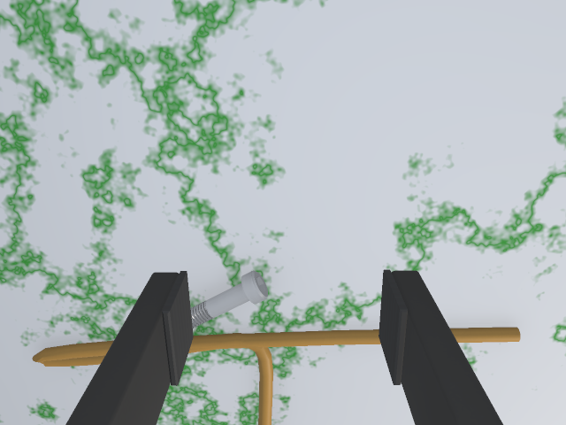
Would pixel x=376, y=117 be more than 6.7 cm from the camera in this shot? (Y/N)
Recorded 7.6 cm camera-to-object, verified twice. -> Y.
